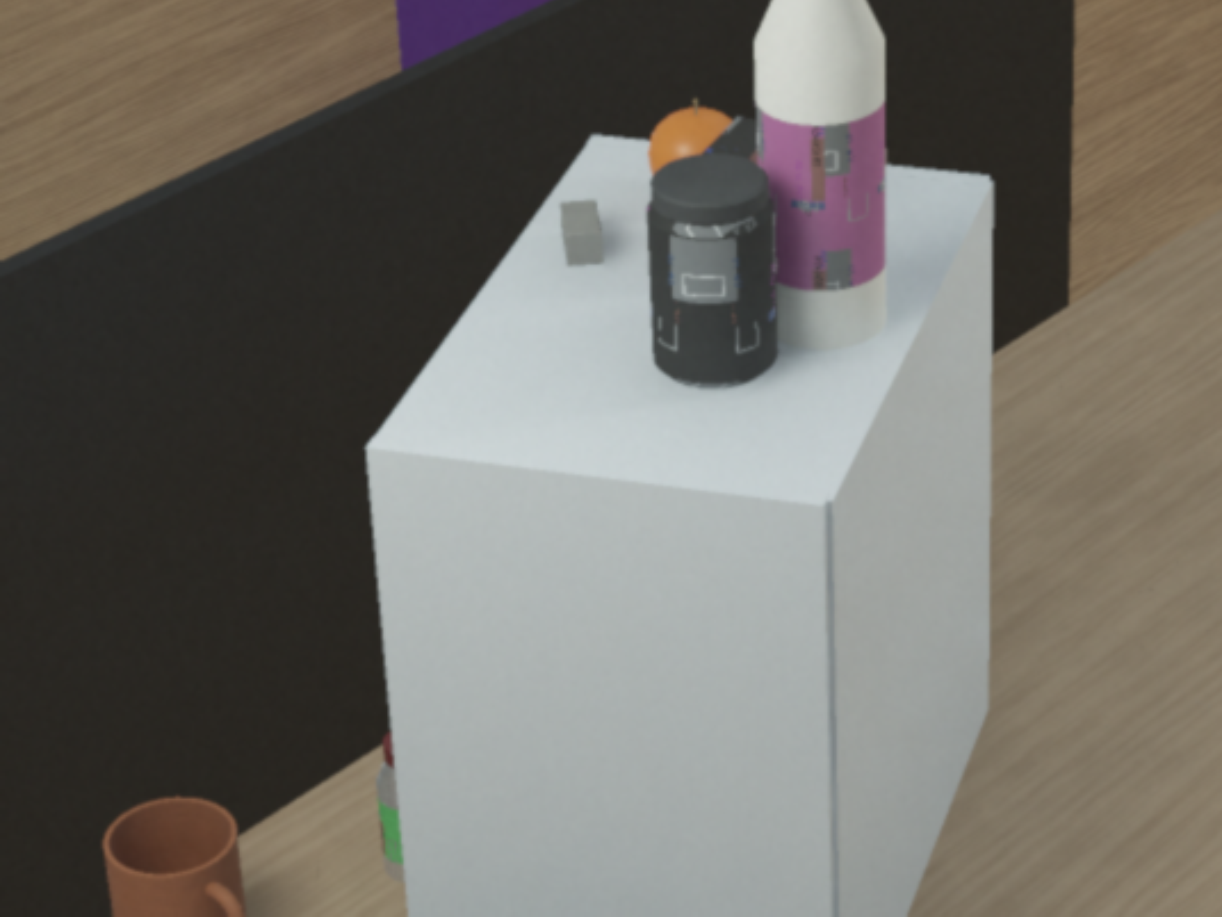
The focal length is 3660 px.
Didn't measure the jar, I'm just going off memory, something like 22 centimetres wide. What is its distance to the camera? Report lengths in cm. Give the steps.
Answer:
Real size ~ 7.2 cm
Edges: (650, 273), (773, 269)
Apparent size = sqrt((773 - 650)**2 + (273 - 269)**2) = 123 px
Depth = focal length * real size / apparent size = 3660 * 7.2 / 123 = 214.2 cm
